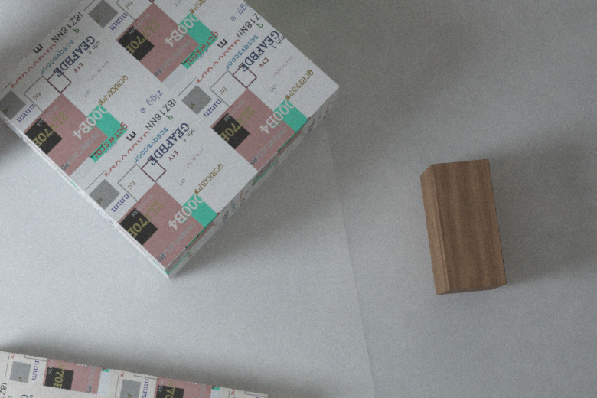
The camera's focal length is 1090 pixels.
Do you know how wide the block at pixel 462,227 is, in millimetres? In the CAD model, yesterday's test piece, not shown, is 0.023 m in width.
59mm.

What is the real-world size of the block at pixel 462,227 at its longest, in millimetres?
106mm.

